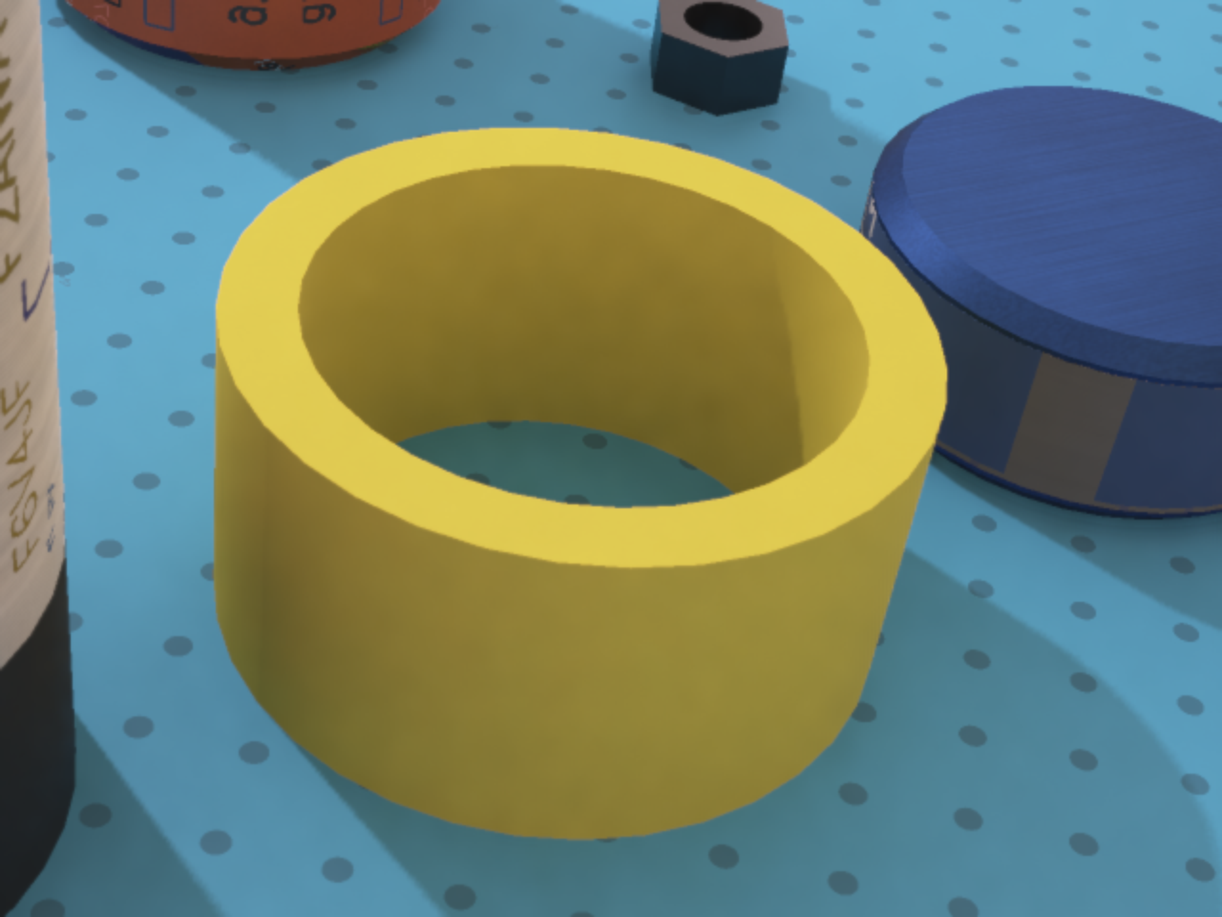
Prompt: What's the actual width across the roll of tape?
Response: Probably around 92 millimetres.

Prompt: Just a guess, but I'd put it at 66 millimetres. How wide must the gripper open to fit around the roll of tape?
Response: 92 millimetres, roughly.

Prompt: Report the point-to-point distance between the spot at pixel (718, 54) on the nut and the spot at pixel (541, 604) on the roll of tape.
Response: That's roughly 195 millimetres.

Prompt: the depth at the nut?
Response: 412 millimetres, roughly.

